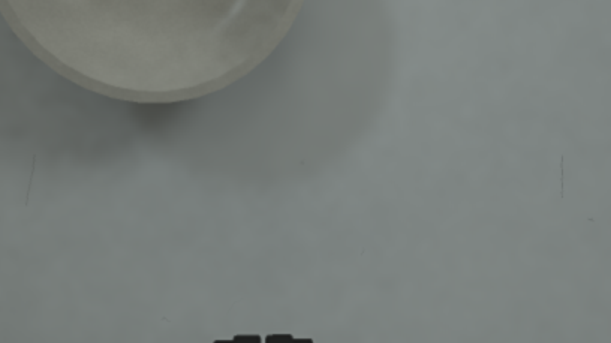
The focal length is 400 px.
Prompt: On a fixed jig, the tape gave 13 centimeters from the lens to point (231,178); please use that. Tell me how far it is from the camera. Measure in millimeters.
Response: 130 mm

